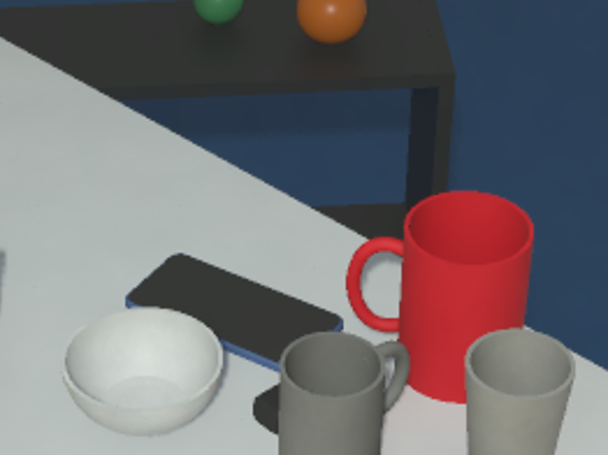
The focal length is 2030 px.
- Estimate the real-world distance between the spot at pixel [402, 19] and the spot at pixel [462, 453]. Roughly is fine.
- I get 4 ft.
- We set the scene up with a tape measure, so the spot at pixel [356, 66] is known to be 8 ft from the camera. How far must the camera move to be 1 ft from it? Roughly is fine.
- Going by the figure you gave, it's 7 ft.
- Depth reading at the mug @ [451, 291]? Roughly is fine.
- Depth: 5 ft.
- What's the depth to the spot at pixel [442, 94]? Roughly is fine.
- It's 8 ft away.
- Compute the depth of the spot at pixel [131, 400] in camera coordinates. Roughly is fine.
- It's 5 ft away.
